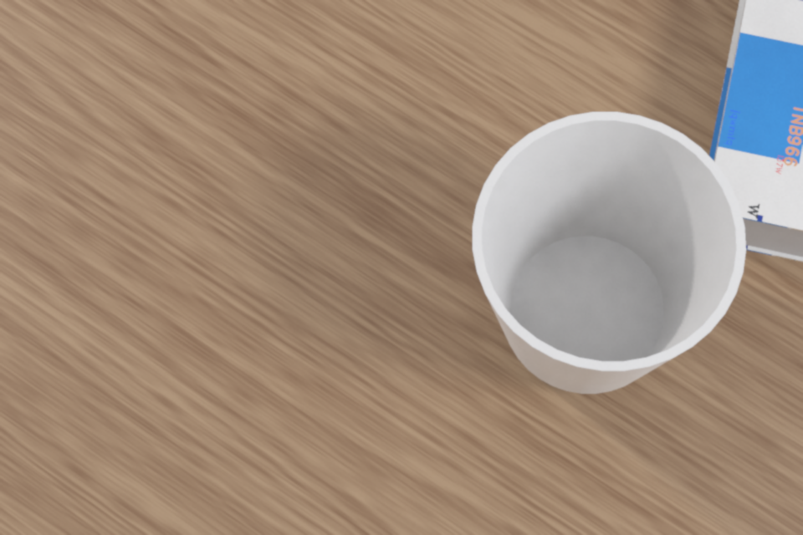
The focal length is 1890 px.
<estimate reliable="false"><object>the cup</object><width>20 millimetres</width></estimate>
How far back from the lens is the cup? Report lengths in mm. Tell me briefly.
I'd estimate 689 millimetres.
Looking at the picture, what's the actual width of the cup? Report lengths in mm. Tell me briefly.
Close to 87 millimetres.
